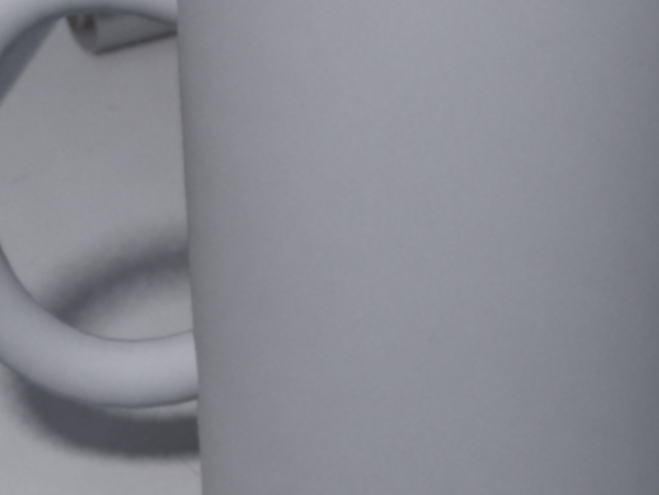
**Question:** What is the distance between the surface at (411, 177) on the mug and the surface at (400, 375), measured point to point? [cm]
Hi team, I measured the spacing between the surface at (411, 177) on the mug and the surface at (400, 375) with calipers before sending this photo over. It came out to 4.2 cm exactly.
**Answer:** 4.2 cm

